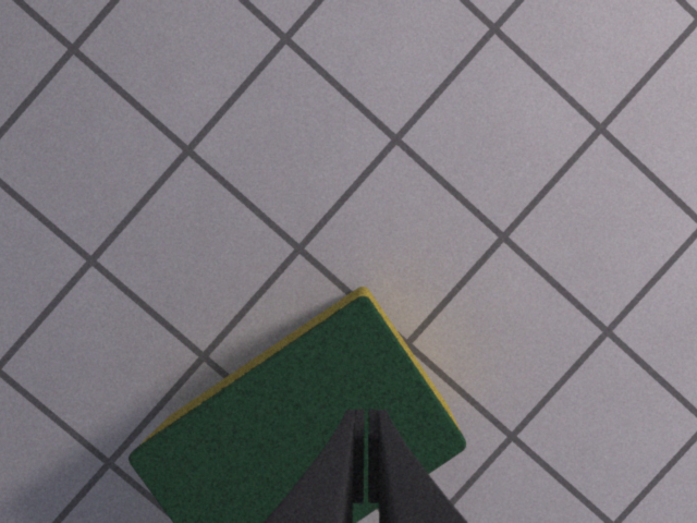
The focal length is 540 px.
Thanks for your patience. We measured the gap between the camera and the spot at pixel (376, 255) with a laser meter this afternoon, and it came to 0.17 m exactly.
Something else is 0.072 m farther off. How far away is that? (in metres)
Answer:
It works out to 0.242 m.
